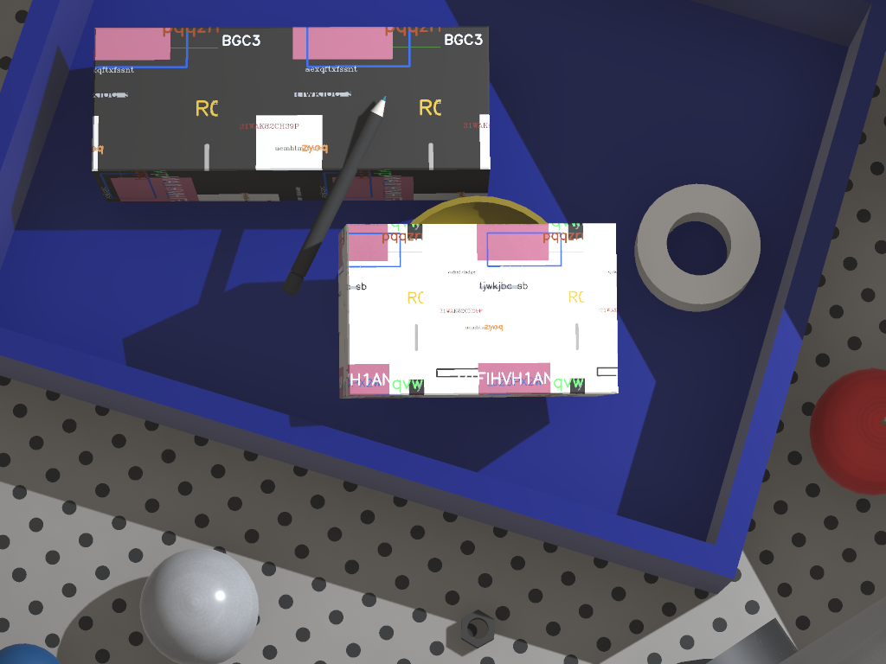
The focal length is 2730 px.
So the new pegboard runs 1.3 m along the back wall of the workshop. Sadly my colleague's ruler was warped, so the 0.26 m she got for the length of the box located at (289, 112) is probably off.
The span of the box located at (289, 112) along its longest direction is 0.19 m.
